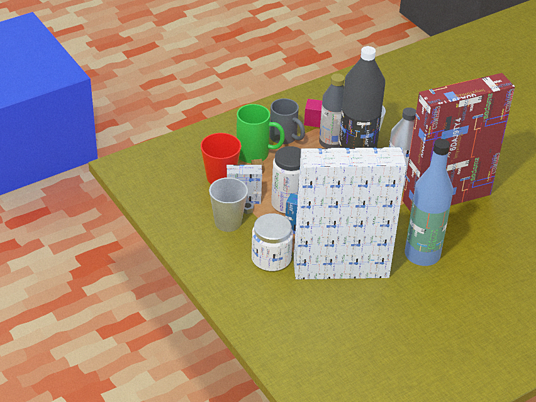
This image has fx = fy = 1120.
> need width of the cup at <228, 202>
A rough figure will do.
7 centimeters
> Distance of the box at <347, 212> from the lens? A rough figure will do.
220 centimeters
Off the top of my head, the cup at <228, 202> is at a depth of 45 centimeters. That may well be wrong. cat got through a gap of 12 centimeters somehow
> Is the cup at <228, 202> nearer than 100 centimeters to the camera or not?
no
